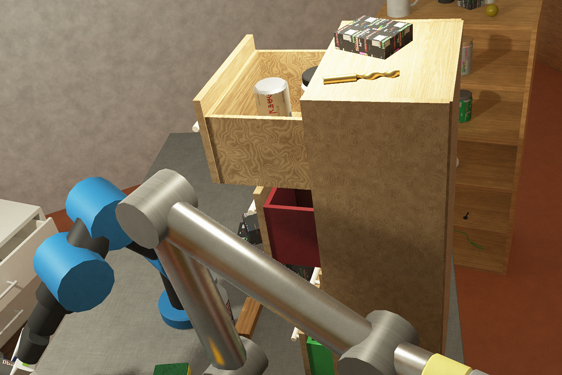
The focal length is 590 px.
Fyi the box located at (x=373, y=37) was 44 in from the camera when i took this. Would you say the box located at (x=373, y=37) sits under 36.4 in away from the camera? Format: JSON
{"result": false}

